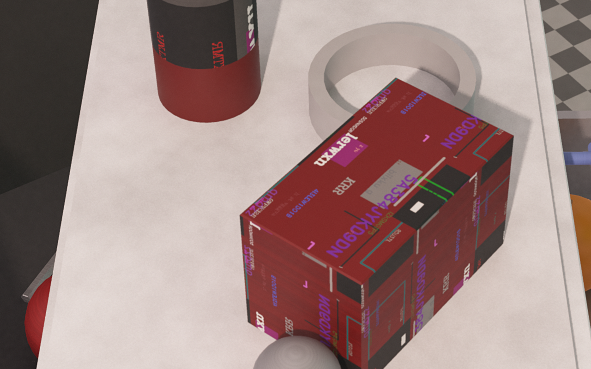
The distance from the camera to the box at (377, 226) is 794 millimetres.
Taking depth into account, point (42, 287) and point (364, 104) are 402 millimetres apart.
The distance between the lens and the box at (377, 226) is 794 millimetres.
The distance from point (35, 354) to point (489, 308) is 523 millimetres.
